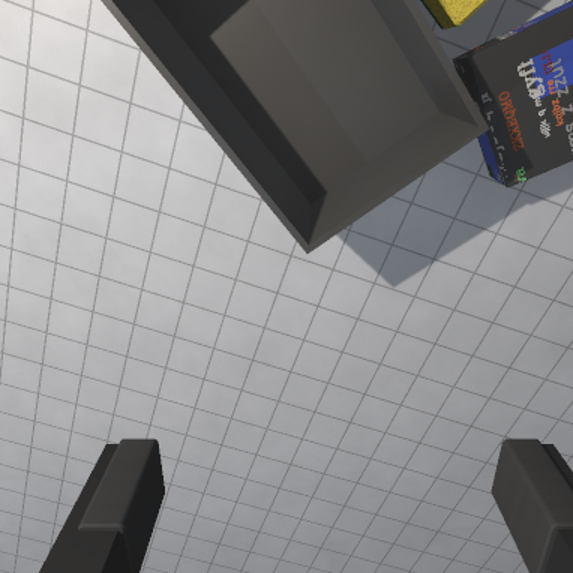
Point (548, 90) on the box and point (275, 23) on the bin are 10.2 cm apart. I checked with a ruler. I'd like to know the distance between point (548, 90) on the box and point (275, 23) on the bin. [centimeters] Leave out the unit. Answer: 10.2
